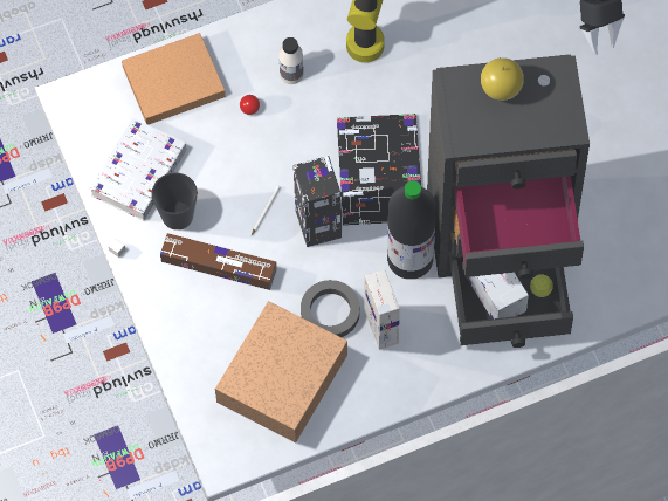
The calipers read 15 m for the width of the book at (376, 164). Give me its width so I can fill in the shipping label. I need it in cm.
Roughly 15 cm. The 15 m figure must have the wrong number or unit.
